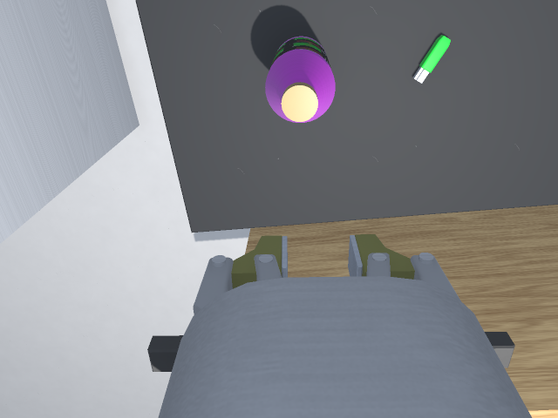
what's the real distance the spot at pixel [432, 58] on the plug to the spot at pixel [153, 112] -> 961mm
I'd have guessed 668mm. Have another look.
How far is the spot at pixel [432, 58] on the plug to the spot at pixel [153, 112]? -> 961mm
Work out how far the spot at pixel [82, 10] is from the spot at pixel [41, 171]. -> 443mm
